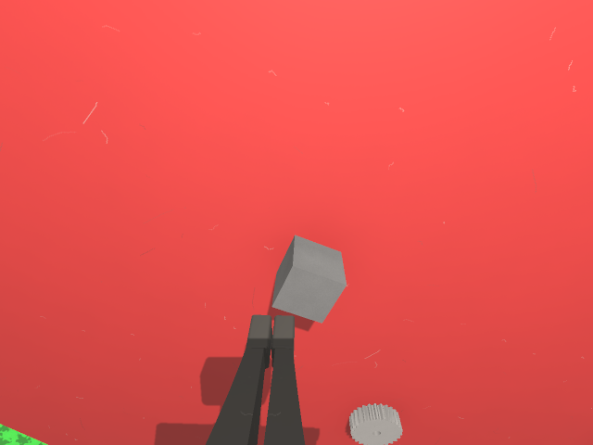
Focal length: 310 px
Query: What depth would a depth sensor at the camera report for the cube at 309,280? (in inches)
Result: 7.4 inches.
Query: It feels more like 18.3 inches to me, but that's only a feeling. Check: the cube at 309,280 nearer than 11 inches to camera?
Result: Yes.
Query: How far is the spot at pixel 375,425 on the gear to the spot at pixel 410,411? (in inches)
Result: 1.6 inches.
